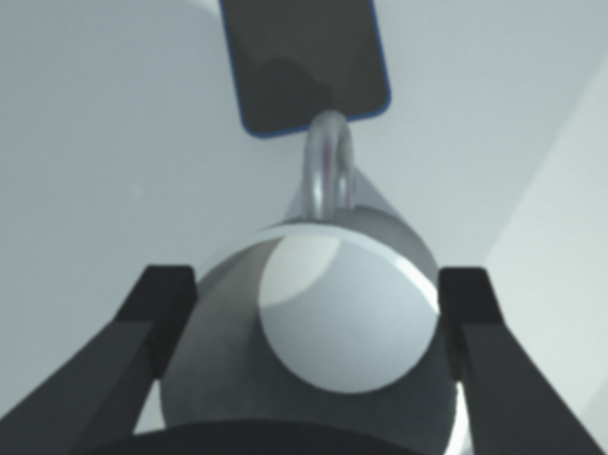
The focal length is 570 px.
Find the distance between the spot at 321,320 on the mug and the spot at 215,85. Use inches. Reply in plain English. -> roughly 4.8 in
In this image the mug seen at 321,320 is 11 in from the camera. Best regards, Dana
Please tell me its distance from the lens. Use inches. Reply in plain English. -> No need to estimate: it's 11 in.
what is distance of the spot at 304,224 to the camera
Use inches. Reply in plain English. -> It's 6.5 in away.
